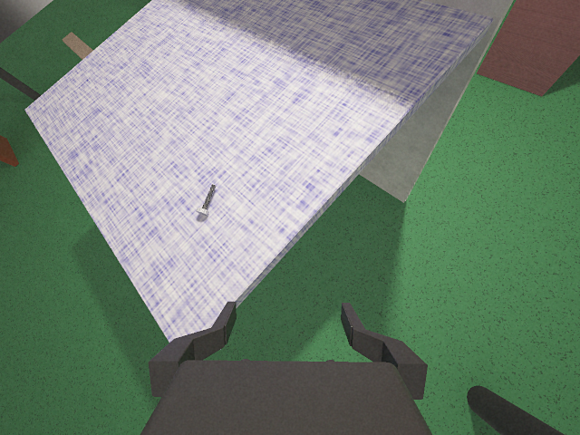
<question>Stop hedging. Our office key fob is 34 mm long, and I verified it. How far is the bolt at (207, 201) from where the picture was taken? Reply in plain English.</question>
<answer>The depth is 388 mm.</answer>
